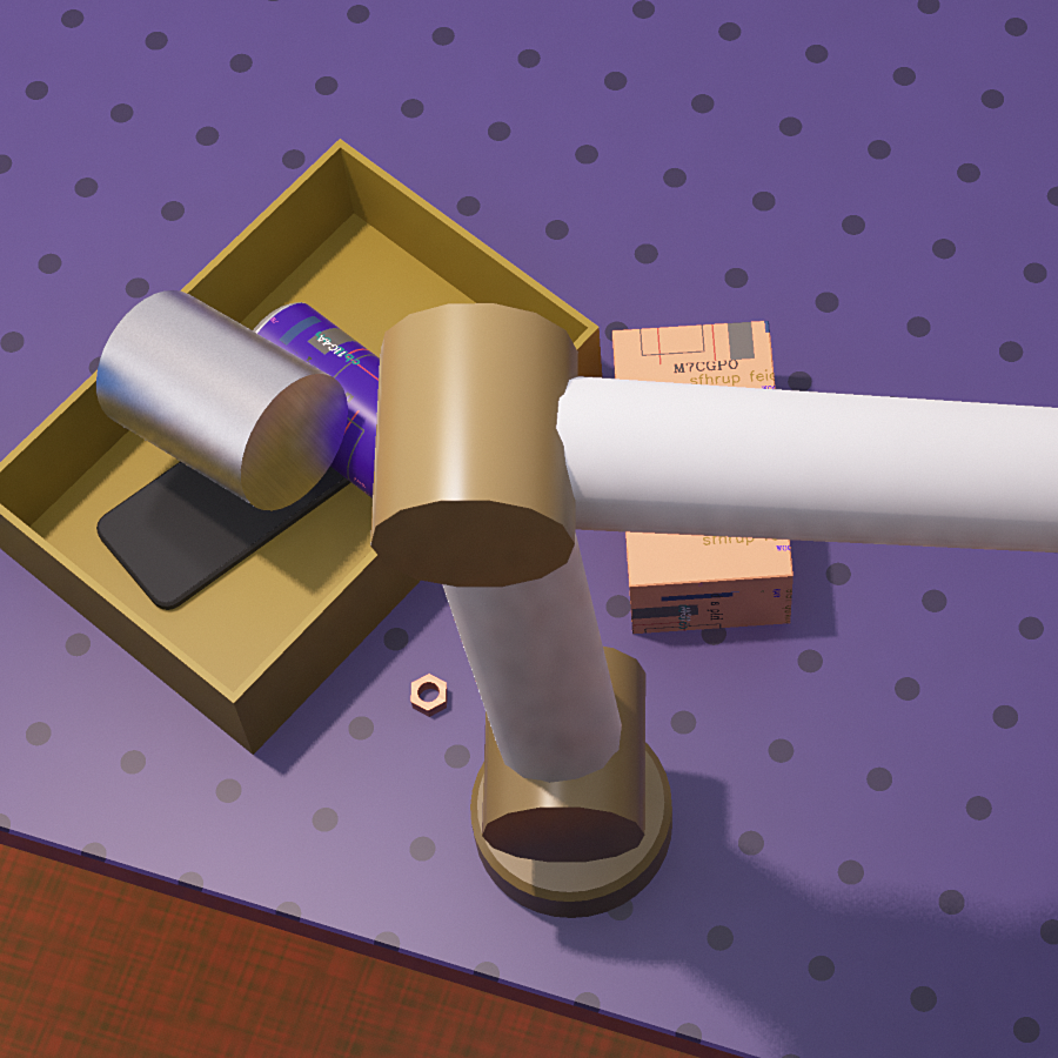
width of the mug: 0.08 m
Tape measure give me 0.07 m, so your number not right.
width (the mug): 0.07 m
